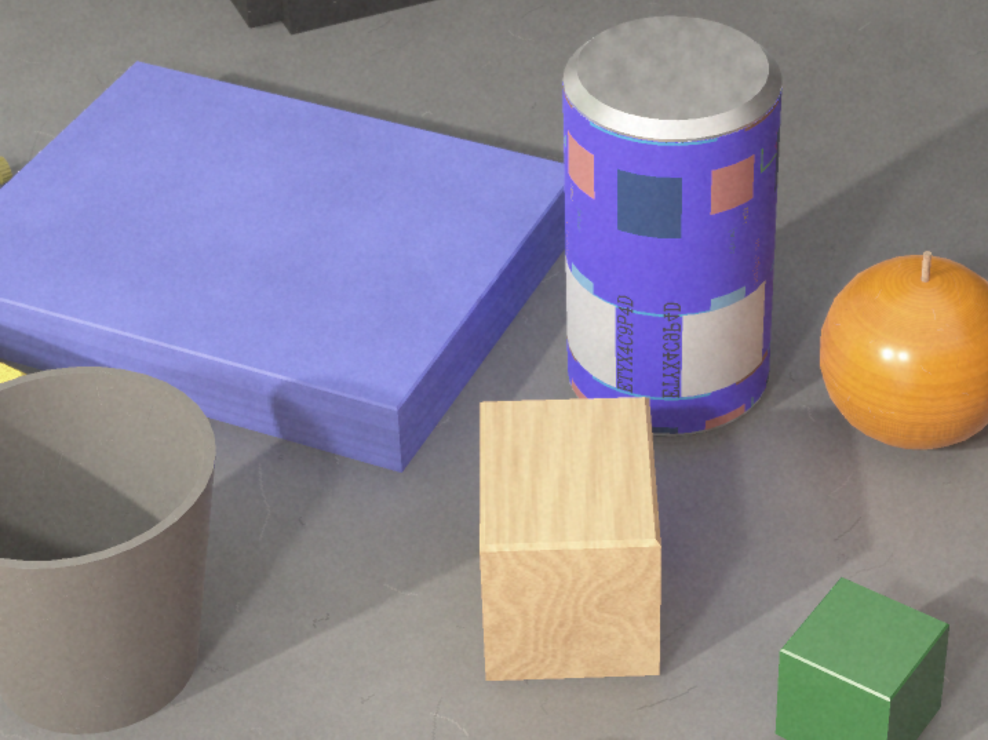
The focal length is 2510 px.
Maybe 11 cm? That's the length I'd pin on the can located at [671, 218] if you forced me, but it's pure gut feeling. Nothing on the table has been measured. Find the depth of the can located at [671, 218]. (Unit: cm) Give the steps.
Physical size ≈ 13.3 cm
Edges: (671, 17), (671, 436)
Apparent size = 436 − 17 = 419 px
Distance = focal length × physical size ÷ apparent size = 2510 × 13.3 ÷ 419 = 79.7 cm
